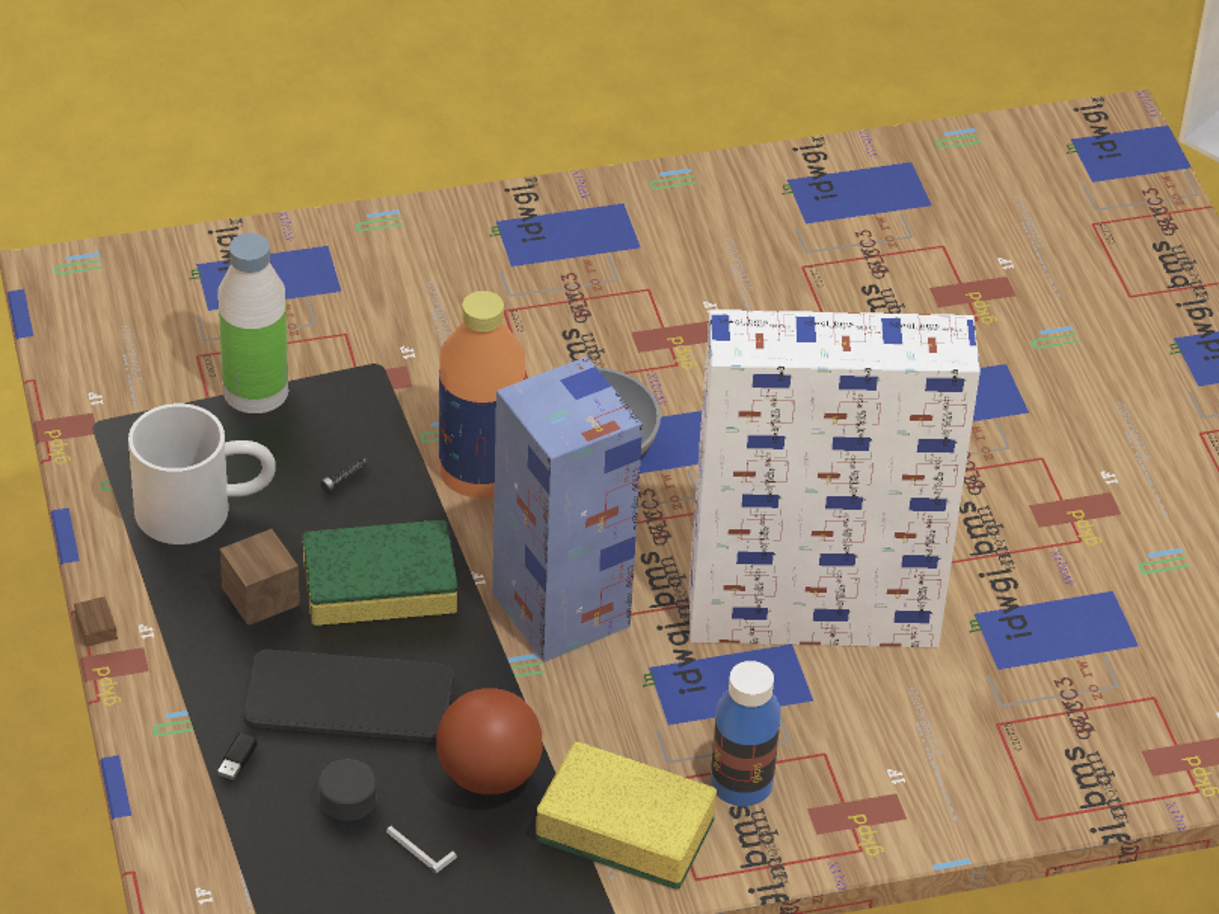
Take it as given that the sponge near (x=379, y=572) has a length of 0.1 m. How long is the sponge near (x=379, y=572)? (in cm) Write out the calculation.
Real size ≈ 10.0 cm (as stated)
No estimate is needed, so the answer is 10.0 cm.
